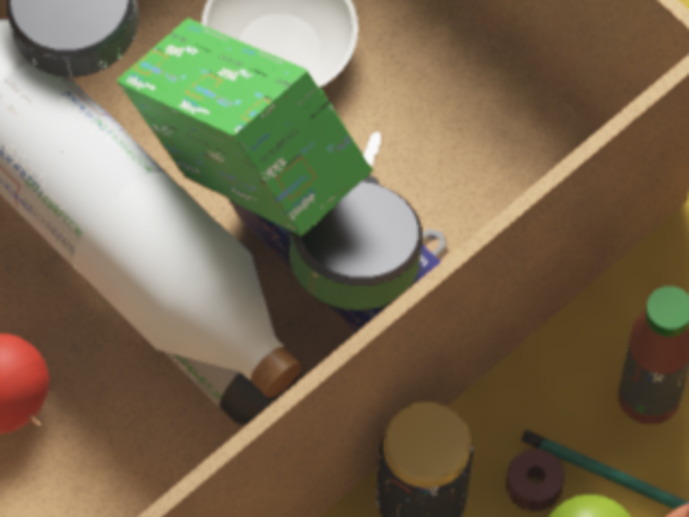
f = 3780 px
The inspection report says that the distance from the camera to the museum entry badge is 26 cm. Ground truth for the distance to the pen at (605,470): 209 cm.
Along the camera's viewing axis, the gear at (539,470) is 208 cm out.
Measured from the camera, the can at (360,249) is 201 cm away.
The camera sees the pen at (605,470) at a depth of 209 cm.
